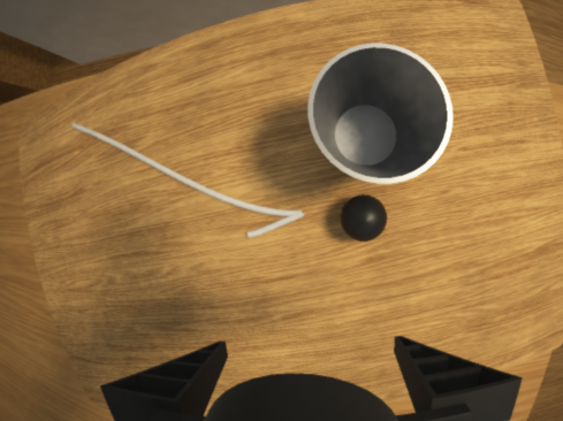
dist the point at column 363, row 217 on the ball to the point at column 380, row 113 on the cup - 10 cm
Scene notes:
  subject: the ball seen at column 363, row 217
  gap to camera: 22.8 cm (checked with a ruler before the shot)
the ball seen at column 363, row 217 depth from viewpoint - 22.8 cm
